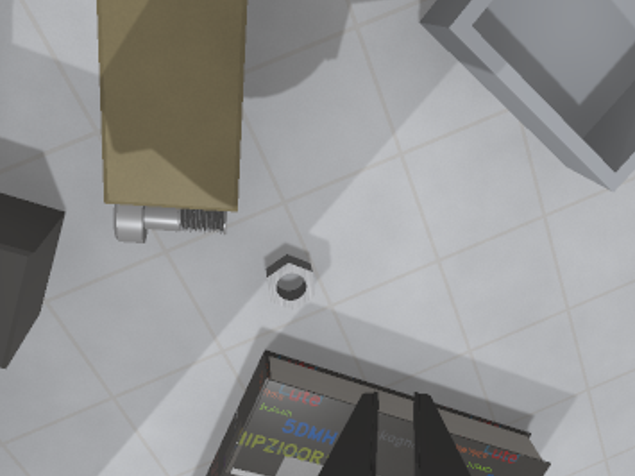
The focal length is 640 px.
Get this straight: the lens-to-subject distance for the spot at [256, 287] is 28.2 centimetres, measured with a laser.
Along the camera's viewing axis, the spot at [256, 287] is 28.2 centimetres out.
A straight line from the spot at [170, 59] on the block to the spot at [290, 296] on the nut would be 11.7 centimetres long.
